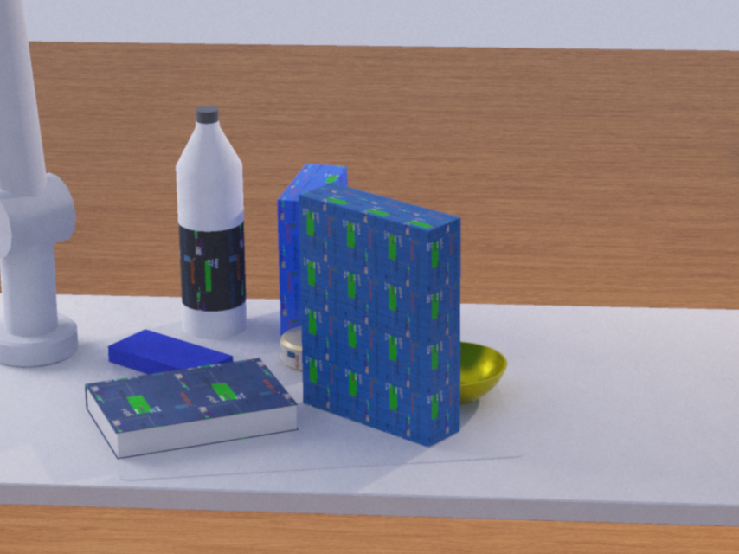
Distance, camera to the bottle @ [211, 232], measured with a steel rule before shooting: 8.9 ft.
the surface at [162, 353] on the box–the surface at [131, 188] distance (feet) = 9.1
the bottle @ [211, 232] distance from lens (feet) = 8.9
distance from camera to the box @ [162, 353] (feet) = 8.7
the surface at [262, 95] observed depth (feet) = 19.9
